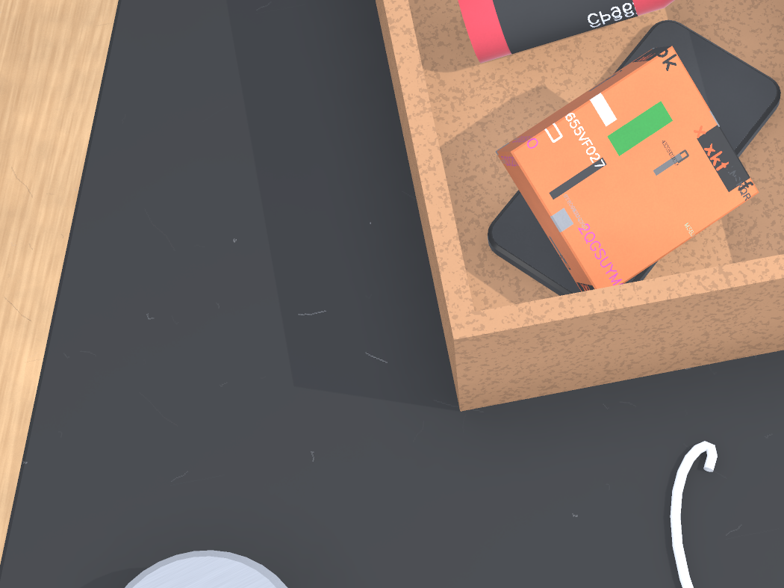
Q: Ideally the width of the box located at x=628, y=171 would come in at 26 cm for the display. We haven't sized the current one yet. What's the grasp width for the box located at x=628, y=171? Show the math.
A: Depth ~ 104.3 cm
Edge pixels: (542, 228), (713, 116)
Size in pixels = sqrt((713 - 542)**2 + (228 - 116)**2) = 204 px
Focal length ~ 2430 px
True size = depth * size in pixels / focal length = 104.3 * 204 / 2430 = 8.8 cm
